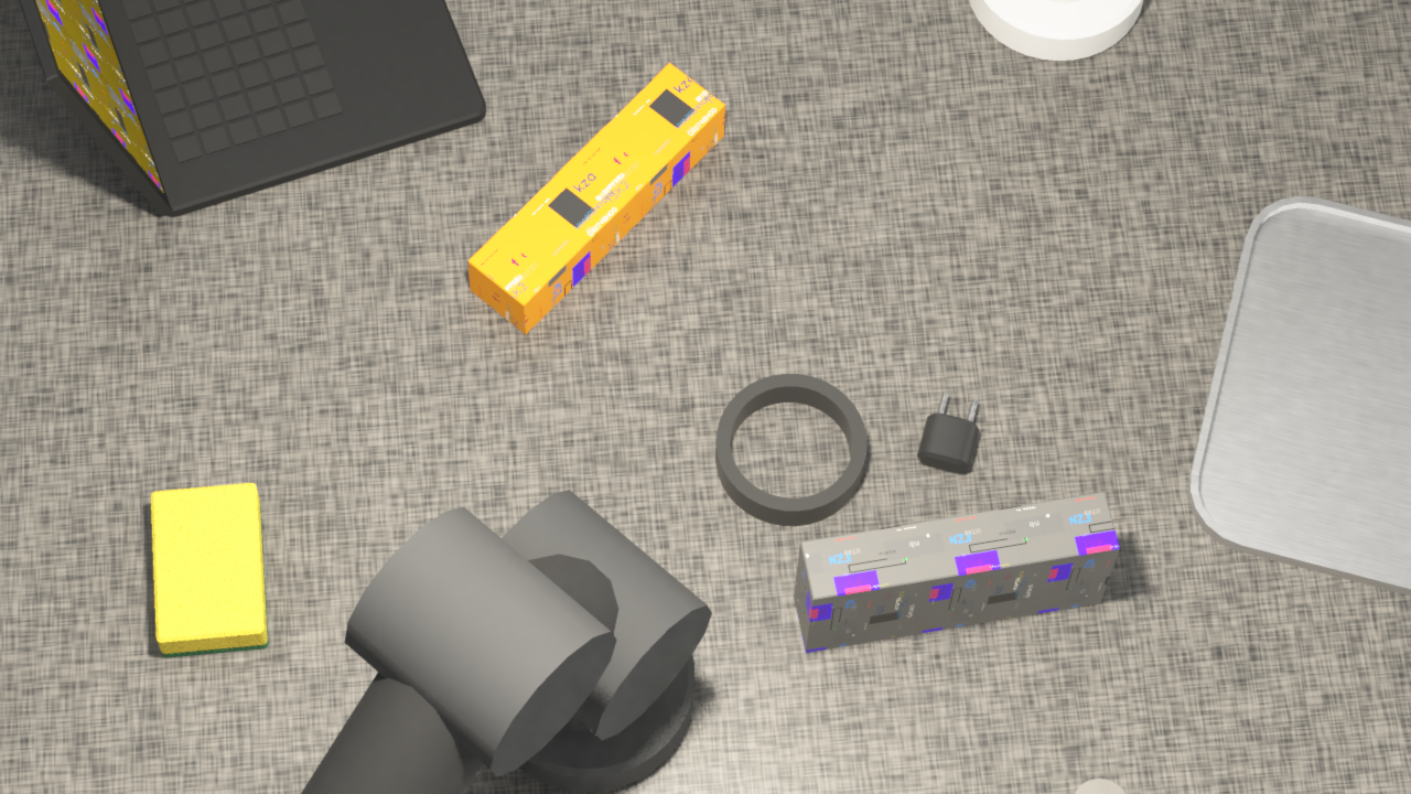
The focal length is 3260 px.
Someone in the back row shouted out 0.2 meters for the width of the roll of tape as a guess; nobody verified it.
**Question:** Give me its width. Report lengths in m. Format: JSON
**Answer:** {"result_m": 0.09}

